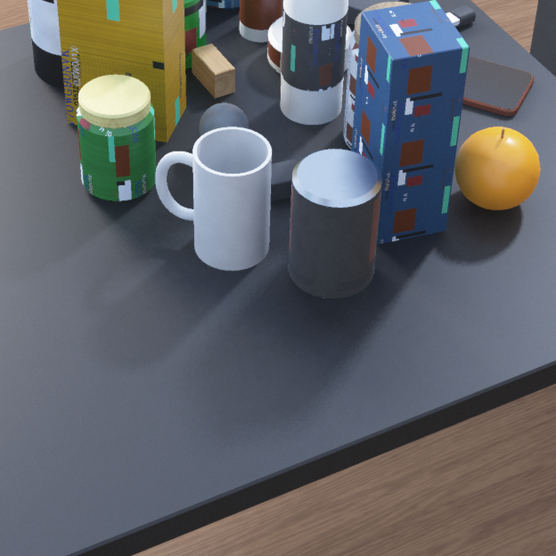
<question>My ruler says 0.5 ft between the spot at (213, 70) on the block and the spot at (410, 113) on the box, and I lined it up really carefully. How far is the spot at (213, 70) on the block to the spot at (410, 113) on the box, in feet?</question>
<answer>0.5 ft</answer>
